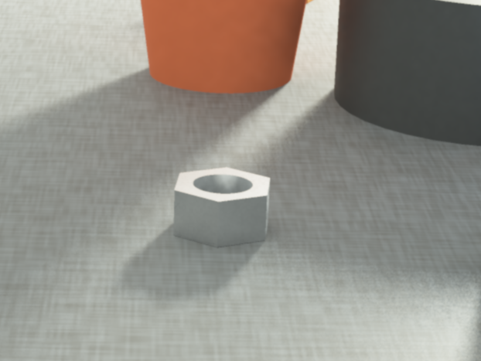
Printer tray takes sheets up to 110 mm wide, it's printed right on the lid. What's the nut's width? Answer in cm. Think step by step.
Distance from the camera ≈ 44.1 cm
Edges: (174, 206), (267, 208)
Apparent span = √((267 − 174)² + (208 − 206)²) = 93 px
Focal length ≈ 1600 px
Physical span = distance from the camera × apparent span / focal length = 44.1 × 93 / 1600 = 2.6 cm
